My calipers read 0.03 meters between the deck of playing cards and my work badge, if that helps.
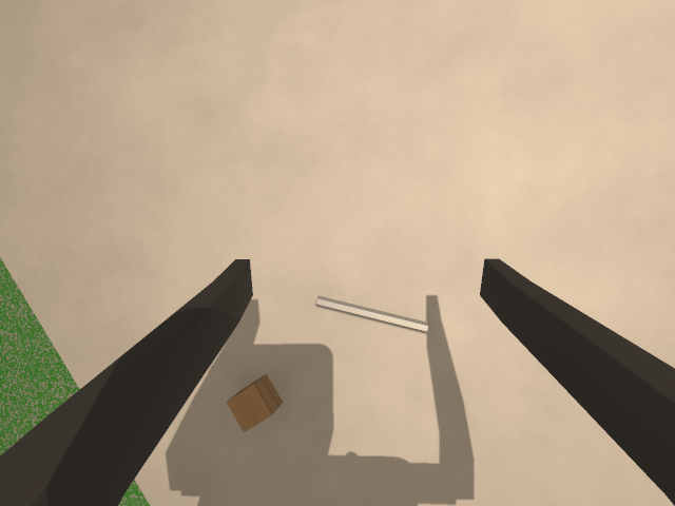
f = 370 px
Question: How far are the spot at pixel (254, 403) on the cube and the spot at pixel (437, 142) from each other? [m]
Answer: approximately 0.21 meters

